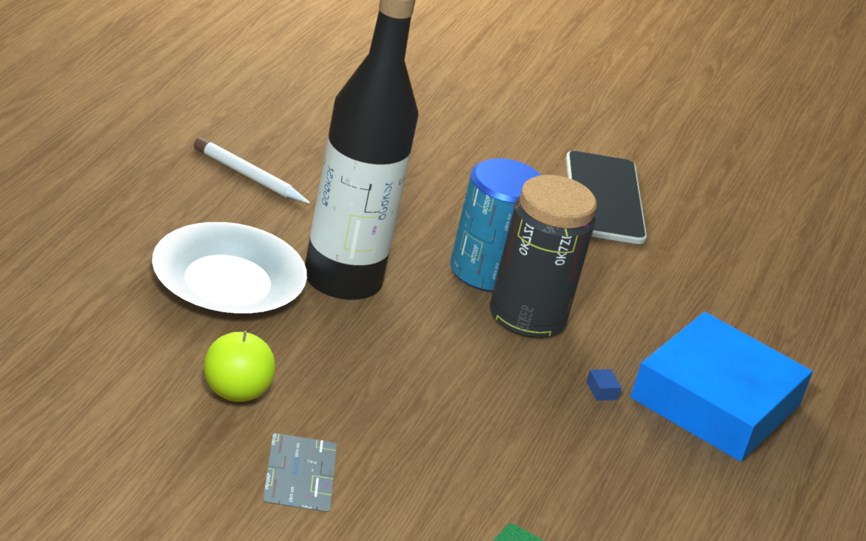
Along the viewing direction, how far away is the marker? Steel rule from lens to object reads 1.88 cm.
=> I think there's been a mix-up: it looks like 1.88 m, not 1.88 cm.
